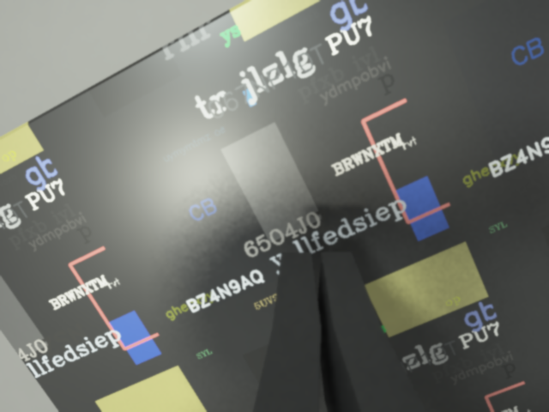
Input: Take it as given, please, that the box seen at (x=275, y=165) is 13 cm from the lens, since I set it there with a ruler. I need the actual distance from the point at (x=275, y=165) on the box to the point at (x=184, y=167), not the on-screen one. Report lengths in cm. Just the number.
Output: 2.6
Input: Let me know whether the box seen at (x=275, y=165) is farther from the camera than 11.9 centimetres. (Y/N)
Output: Y.
